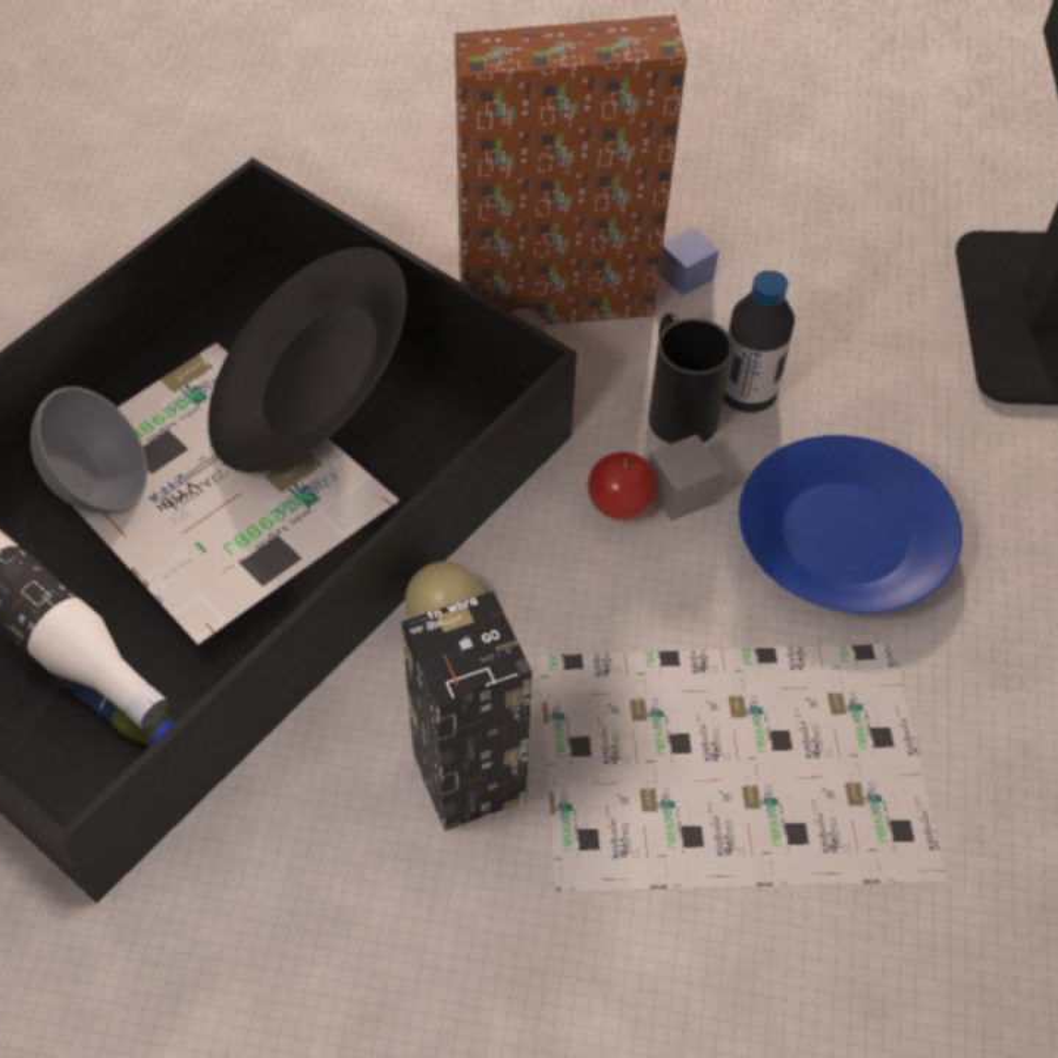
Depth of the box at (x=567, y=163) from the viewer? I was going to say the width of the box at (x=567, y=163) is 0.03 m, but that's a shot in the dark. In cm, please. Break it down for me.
True size ≈ 19.0 cm
Endpoints: (457, 173), (671, 168)
Size in the image = √((671 − 457)² + (173 − 168)²) = 214 px
Focal length ≈ 1550 px
Depth = focal length × true size / size in the image = 1550 × 19.0 / 214 = 137.6 cm
